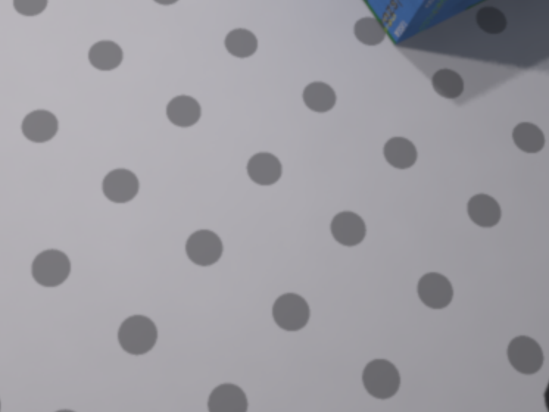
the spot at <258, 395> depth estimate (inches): 10
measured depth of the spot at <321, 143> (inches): 11.4
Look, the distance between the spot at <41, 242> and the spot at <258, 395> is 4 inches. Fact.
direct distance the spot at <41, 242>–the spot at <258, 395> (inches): 4
